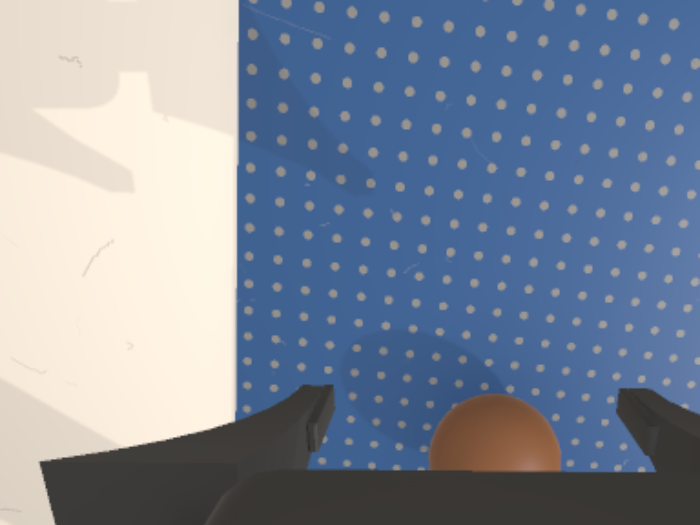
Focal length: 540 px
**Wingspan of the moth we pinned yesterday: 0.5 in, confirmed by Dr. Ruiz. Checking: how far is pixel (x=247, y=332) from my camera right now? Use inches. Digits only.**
8

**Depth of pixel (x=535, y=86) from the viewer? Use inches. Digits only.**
6.8

